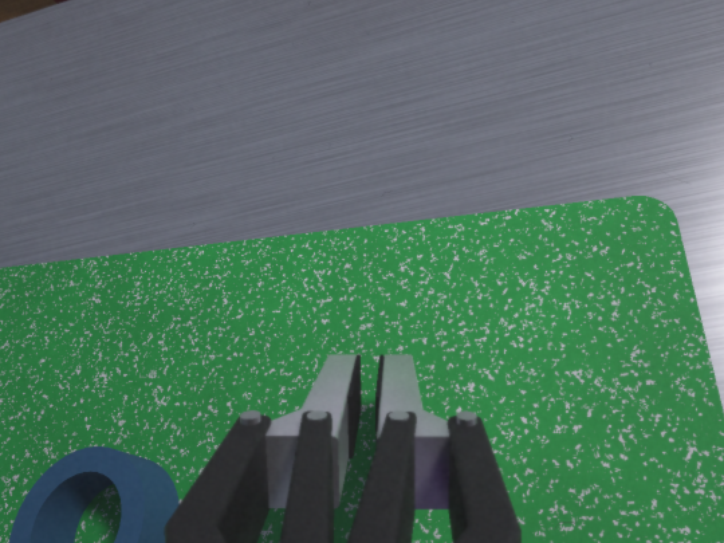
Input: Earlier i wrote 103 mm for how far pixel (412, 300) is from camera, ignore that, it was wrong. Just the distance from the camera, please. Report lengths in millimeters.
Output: 205 mm
